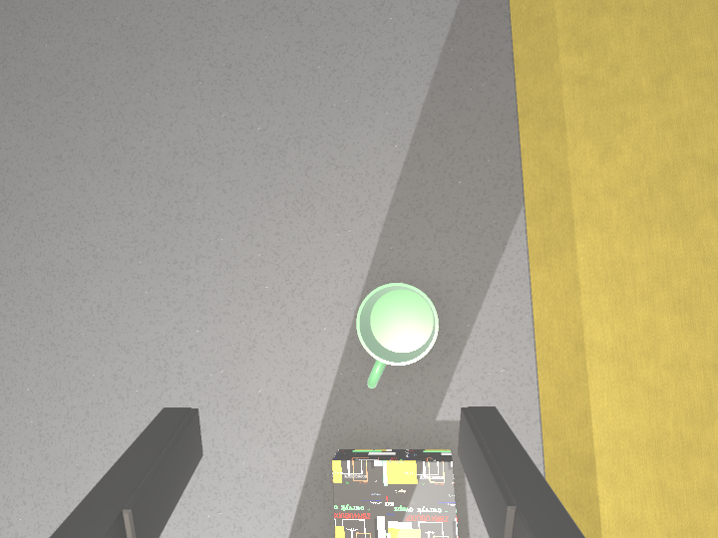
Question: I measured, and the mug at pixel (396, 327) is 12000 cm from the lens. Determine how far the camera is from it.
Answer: It looks closer to 46.4 cm, so I'd double-check that 12000 cm.

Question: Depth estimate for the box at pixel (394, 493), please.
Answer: approx. 41.6 cm

